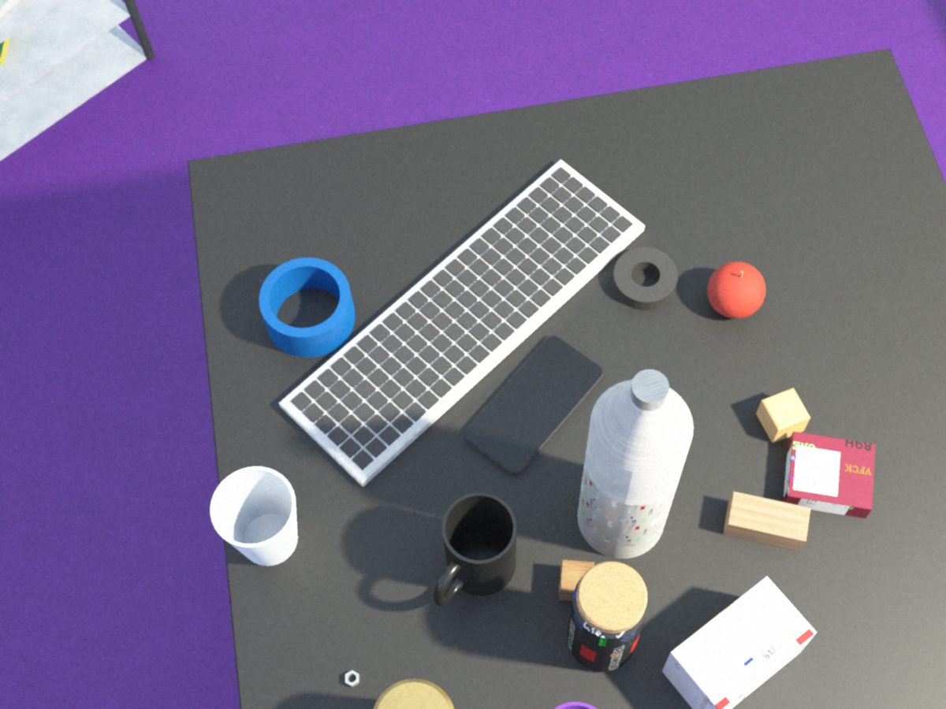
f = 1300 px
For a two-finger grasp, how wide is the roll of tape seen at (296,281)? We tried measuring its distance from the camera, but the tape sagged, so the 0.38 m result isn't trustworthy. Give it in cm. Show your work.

Distance from the camera ~ 139.0 cm
Edges: (263, 318), (351, 296)
Apparent size = sqrt((351 - 263)**2 + (318 - 296)**2) = 91 px
Actual size = distance from the camera * apparent size / focal length = 139.0 * 91 / 1300 = 9.7 cm
